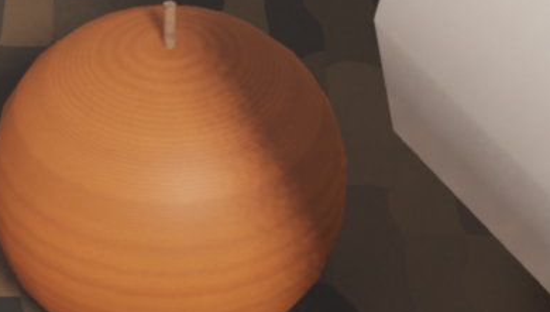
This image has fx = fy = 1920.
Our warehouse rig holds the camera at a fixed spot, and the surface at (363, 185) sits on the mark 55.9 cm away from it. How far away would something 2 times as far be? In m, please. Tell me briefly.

That would be 1.118 m.

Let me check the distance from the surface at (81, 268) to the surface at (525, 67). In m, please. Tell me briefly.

Straight line: 0.192 m.

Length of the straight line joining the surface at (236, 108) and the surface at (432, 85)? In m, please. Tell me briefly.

It comes to 0.151 m.

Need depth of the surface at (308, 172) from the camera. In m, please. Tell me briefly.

It's 0.463 m away.

